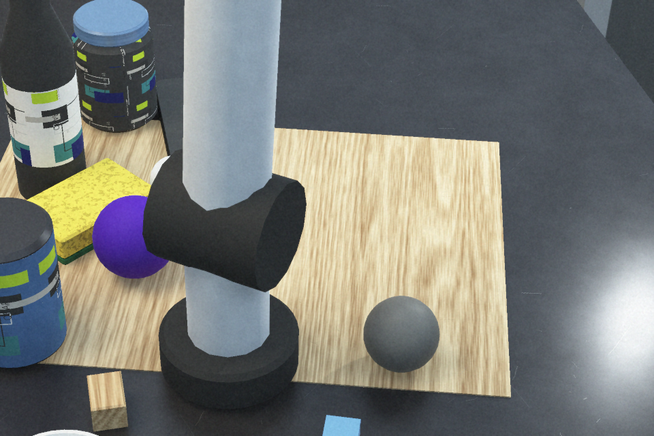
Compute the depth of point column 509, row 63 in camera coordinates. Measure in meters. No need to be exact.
Around 1.33 m

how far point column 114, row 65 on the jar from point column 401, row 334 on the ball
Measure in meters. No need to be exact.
Around 0.4 m

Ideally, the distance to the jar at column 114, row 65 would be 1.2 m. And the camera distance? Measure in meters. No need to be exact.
Around 1.17 m

